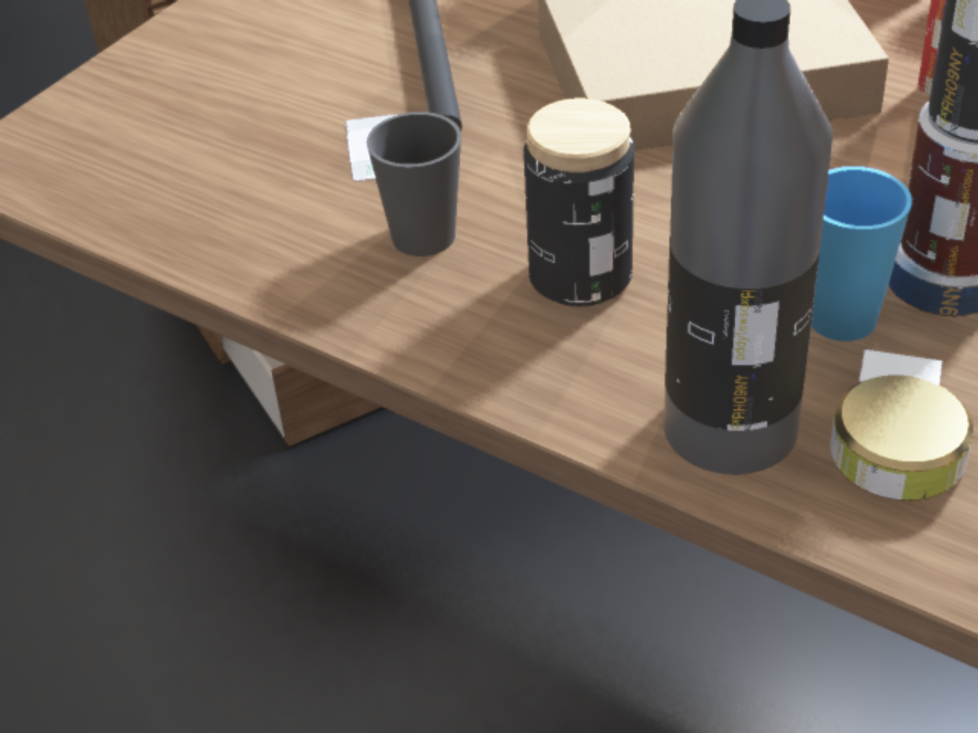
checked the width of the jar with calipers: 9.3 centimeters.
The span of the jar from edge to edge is 9.3 centimeters.
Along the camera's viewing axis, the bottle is 111.2 centimeters out.
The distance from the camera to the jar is 134.1 centimeters.
